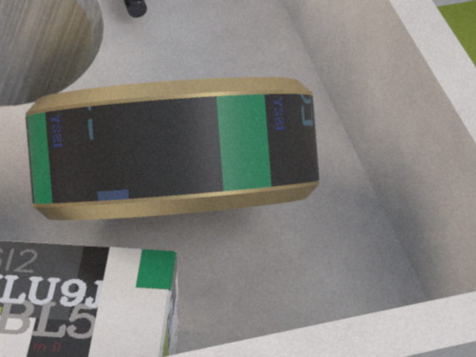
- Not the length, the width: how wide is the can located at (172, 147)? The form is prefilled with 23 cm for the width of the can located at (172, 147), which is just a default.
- Probably around 3.5 cm.
